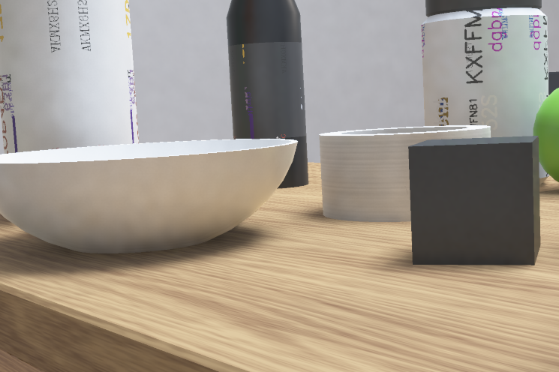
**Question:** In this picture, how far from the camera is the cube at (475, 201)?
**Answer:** approx. 14.4 in

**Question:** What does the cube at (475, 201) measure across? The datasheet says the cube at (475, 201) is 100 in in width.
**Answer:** That 100 in doesn't fit this picture. I'd estimate 2 in.

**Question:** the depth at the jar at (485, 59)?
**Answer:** approx. 24.7 in

